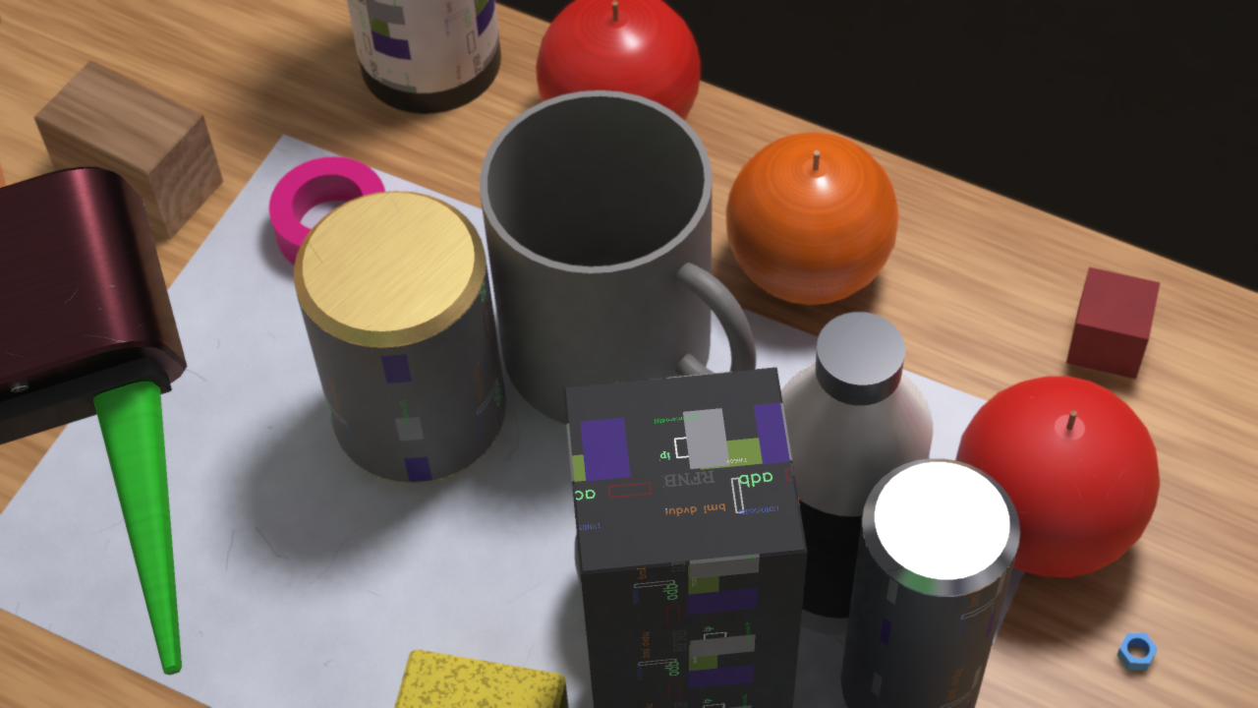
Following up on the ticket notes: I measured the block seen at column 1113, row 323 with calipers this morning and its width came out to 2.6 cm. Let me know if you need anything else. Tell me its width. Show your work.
True span ≈ 2.6 cm (your figure)
Answer: 2.6 cm
